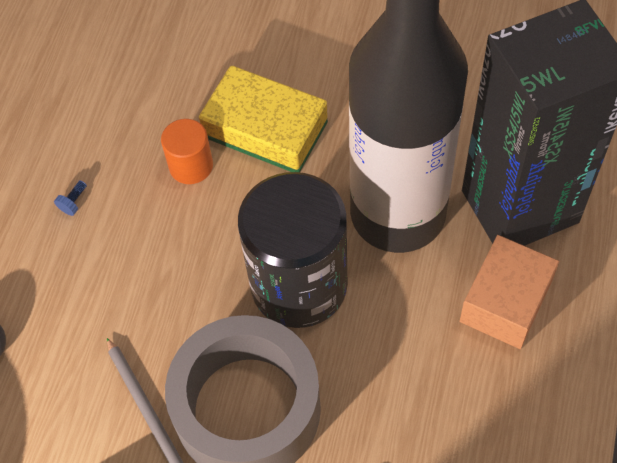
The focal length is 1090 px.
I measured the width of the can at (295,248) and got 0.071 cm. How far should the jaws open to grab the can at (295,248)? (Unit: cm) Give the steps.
0.071 cm can't be right, so I'll go by the picture.
Depth ≈ 73.8 cm
Edges: (242, 252), (347, 247)
Apparent size = √((347 - 242)² + (252 - 247)²) = 105 px
Actual size = depth × apparent size / focal length = 73.8 × 105 / 1090 = 7.1 cm
